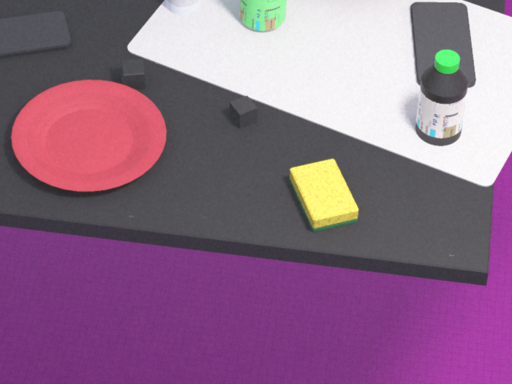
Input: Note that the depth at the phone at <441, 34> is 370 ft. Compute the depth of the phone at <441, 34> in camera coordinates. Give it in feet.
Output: That 370 ft doesn't fit this picture. I'd estimate 8.6 ft.
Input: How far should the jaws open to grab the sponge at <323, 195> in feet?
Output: Roughly 0.2 ft.
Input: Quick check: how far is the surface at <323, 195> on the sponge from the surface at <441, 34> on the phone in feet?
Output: Roughly 1.1 ft.
